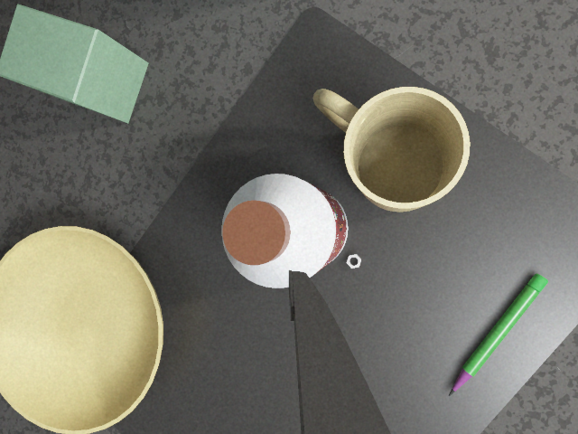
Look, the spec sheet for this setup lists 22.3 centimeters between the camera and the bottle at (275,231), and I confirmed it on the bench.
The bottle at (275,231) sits 22.3 centimeters from the camera.
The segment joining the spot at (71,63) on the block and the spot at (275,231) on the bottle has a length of 21.5 centimeters.
